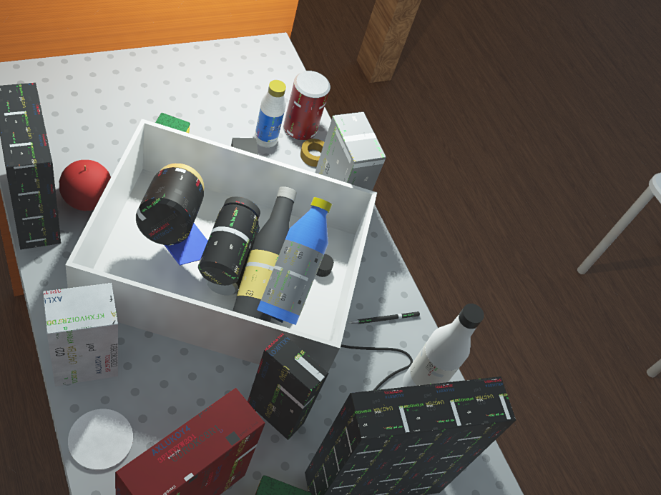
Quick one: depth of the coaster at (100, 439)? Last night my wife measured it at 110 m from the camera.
That 110 m doesn't fit this picture. I'd estimate 108.4 cm.
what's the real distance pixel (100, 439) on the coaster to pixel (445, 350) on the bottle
49.3 cm
